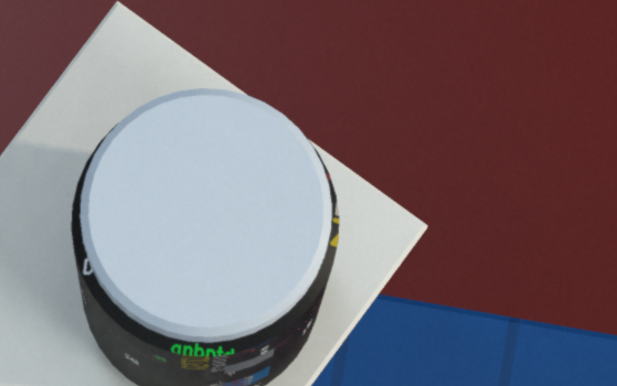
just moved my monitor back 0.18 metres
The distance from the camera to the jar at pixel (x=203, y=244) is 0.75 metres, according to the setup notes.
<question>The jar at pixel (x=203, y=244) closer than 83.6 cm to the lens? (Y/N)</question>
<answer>Y</answer>
